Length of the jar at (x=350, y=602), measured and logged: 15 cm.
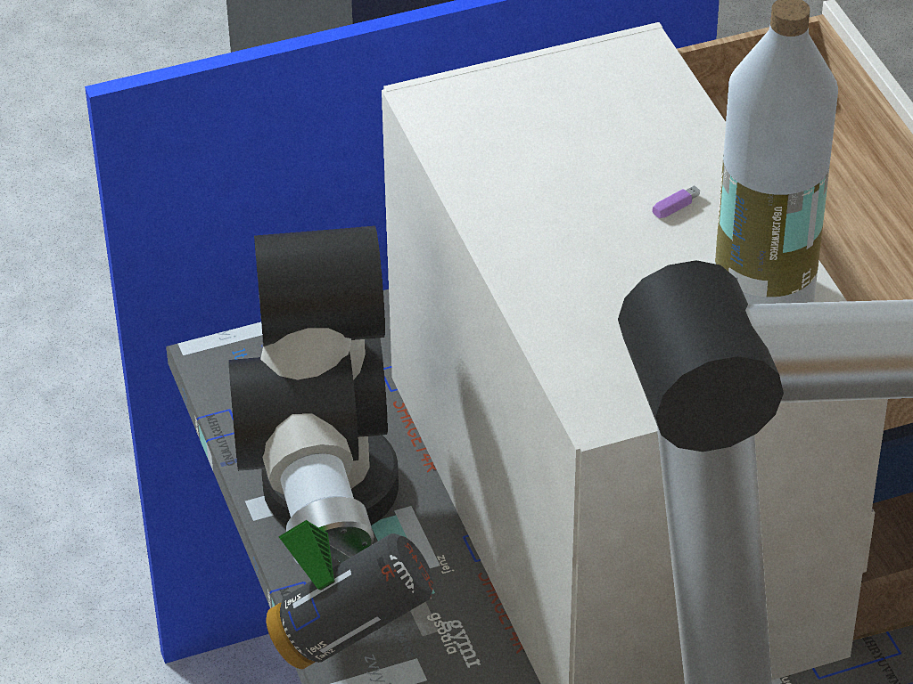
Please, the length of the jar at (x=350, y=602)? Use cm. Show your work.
Actual span = 15.0 cm (as stated)
No estimate is needed, so the answer is 15.0 cm.
